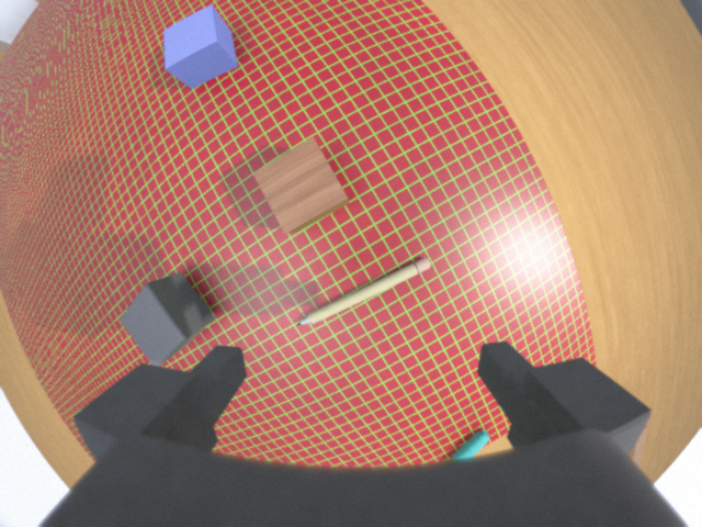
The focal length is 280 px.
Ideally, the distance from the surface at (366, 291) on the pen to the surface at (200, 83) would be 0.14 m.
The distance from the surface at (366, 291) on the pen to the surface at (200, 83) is 0.19 m.
